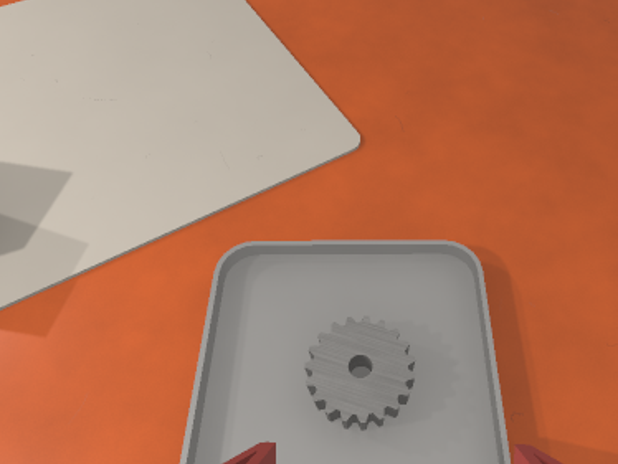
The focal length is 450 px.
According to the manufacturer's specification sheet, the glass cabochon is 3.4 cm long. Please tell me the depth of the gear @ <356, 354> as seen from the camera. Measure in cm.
Approx. 20.6 cm.
